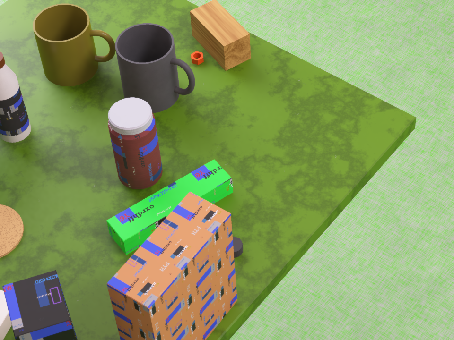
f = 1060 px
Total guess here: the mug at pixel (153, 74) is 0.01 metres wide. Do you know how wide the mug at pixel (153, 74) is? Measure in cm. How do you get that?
Distance from the camera: about 162.4 cm
Opposite edges: (121, 82), (175, 52)
Apparent size = sqrt((175 - 121)^2 + (82 - 52)^2) = 62 px
Real size = distance from the camera * apparent size / focal length = 162.4 * 62 / 1060 = 9.5 cm
